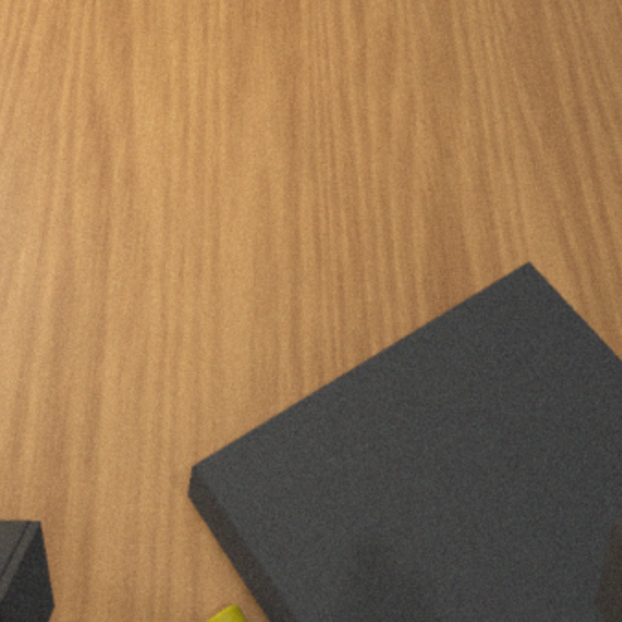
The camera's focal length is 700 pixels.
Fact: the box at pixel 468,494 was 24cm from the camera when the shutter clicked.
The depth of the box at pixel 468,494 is 24cm.
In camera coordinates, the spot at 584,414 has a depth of 26.5cm.
